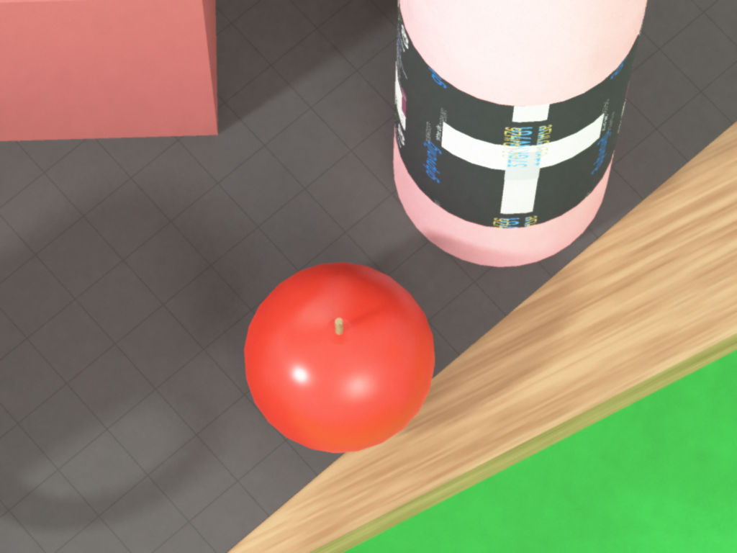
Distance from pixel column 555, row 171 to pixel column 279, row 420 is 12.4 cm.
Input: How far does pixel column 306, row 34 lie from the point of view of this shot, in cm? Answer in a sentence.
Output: The camera is 110.6 cm from pixel column 306, row 34.
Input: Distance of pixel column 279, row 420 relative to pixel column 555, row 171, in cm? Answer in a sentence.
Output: That's given as 12.4 cm.
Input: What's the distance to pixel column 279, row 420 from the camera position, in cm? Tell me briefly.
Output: 102.1 cm from the camera.
